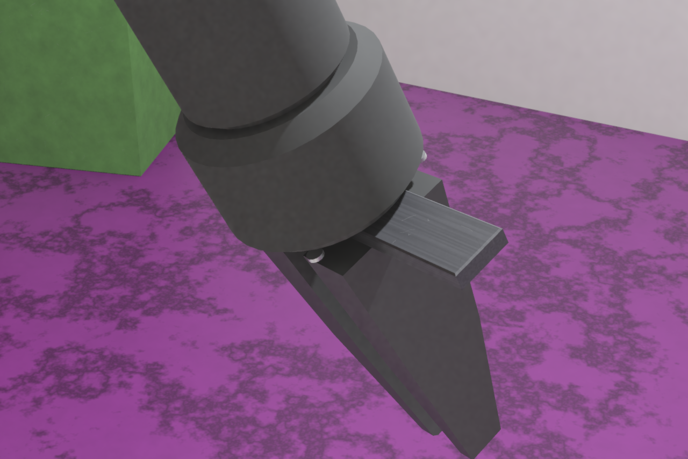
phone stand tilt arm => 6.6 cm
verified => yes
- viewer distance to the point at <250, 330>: 239.7 cm
